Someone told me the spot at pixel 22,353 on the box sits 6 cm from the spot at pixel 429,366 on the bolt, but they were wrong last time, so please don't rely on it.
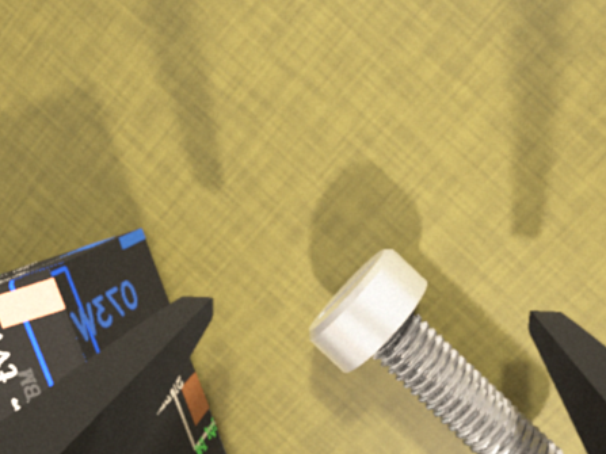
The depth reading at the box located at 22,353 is 15 cm.
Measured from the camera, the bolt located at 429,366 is 15 cm away.
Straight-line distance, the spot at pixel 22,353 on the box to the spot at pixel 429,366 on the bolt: 9 cm.
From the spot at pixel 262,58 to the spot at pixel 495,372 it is 10 cm.
